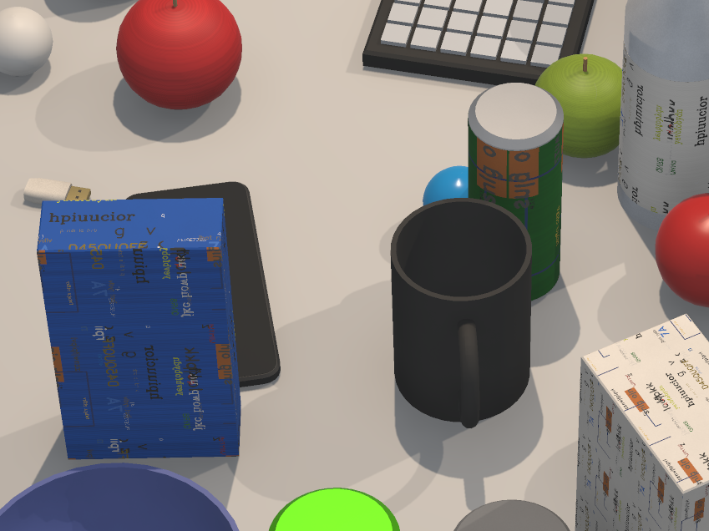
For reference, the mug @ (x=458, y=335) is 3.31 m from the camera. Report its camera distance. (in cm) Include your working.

Distance ≈ 331.0 cm (your figure)
Answer: 331.0 cm
